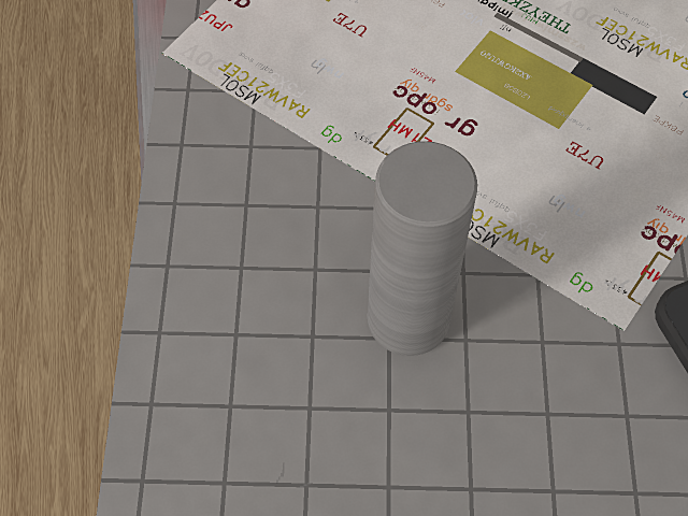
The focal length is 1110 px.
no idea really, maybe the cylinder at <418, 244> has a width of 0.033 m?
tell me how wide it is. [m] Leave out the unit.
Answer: 0.027
